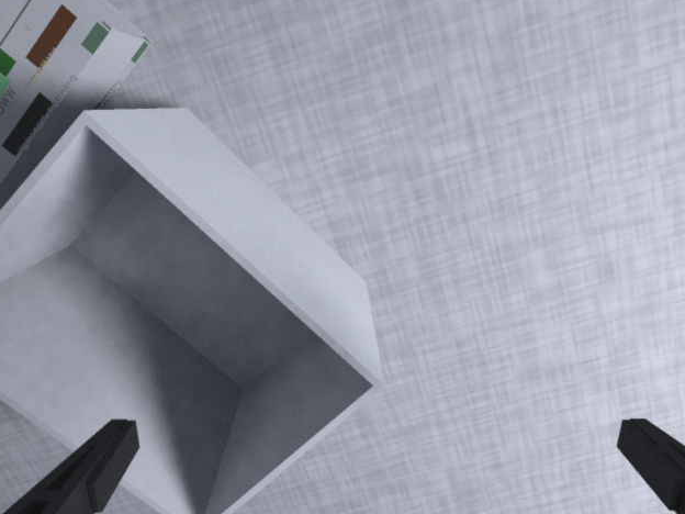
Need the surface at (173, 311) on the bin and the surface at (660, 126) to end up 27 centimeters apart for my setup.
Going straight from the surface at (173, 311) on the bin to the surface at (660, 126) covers 22 centimeters.
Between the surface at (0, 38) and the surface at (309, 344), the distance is 15 centimeters.
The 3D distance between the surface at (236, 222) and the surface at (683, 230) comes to 19 centimeters.
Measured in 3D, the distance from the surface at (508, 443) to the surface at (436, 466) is 4 centimeters.
